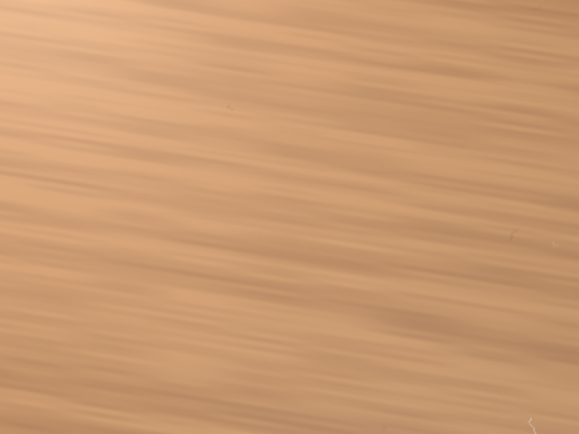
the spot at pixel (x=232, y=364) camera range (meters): 0.272
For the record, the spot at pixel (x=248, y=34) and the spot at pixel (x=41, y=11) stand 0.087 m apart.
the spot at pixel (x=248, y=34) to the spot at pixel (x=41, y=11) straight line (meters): 0.087
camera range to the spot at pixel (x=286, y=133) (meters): 0.274
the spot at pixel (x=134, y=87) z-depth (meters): 0.272
